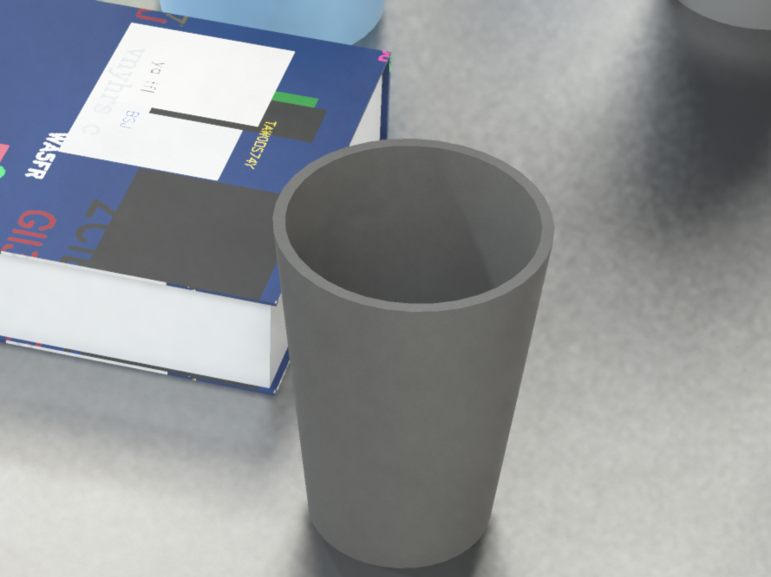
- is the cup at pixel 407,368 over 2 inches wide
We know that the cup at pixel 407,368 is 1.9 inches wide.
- No
